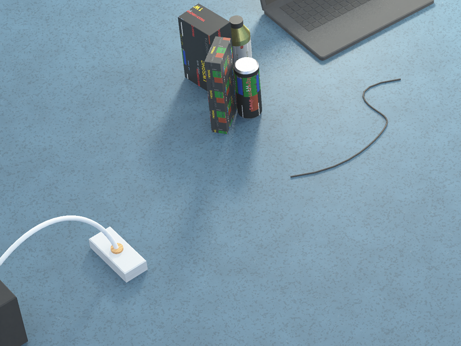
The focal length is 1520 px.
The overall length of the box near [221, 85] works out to 0.21 m.
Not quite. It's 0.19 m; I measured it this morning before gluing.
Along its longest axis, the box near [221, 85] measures 0.19 m.
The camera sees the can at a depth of 2.83 m.
